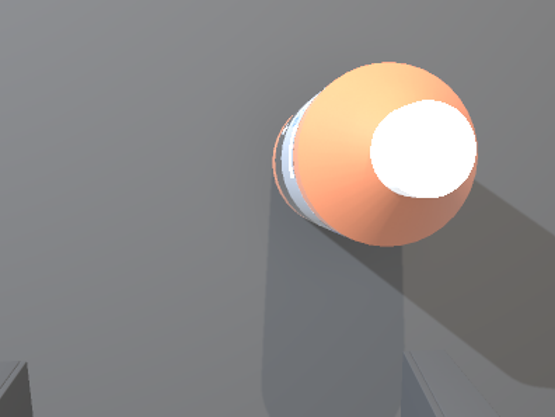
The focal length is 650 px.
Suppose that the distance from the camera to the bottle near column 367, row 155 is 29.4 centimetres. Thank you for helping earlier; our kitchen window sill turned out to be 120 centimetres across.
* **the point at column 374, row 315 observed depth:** 48.1 centimetres
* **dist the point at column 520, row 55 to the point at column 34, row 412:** 43.5 centimetres
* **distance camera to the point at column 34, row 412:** 46 centimetres
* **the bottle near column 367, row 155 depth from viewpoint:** 29.4 centimetres
